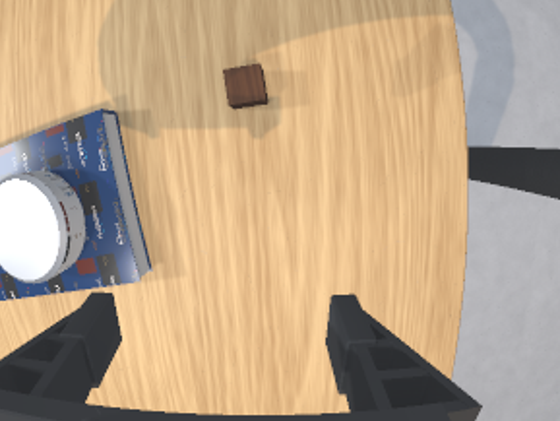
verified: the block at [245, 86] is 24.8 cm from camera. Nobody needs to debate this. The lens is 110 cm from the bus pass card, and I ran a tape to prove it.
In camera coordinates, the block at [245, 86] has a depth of 24.8 cm.
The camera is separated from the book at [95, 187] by 26.2 cm.
